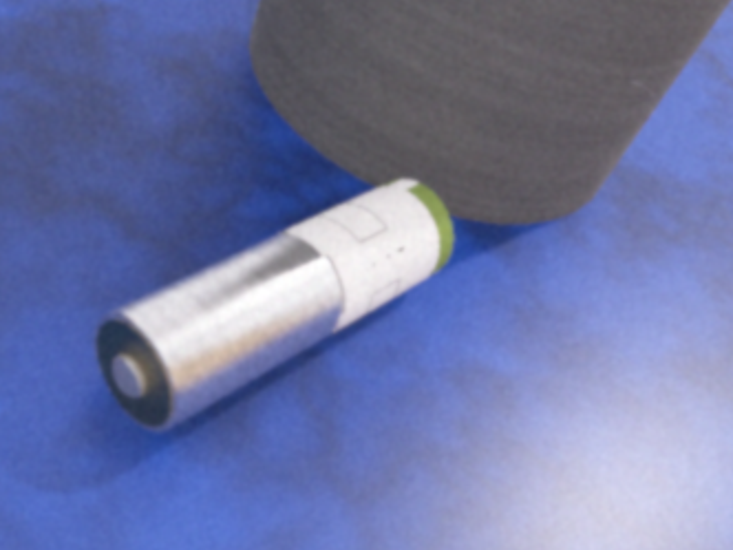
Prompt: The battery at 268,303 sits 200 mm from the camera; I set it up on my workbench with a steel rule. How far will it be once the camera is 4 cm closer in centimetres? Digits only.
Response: 16

